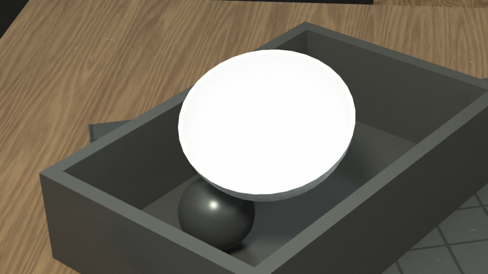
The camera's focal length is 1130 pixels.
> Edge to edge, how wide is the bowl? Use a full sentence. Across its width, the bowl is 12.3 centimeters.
The width of the bowl is 12.3 centimeters.
